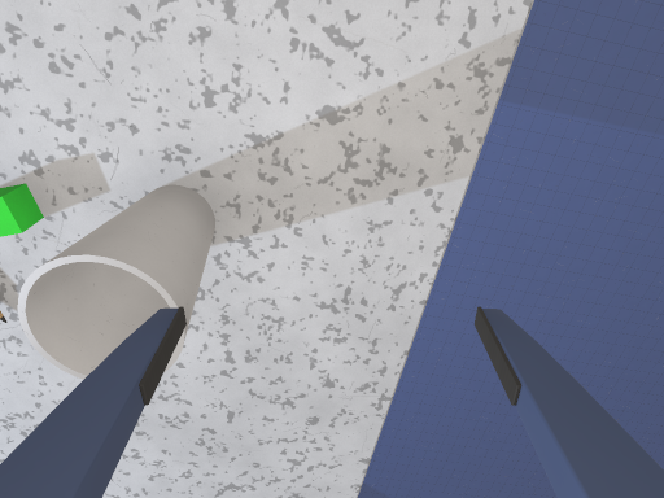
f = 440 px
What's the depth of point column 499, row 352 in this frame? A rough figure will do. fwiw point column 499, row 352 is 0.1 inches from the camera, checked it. That 0.1 inches doesn't fit this picture. I'd estimate 4 inches.
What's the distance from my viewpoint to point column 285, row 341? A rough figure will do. 13 inches
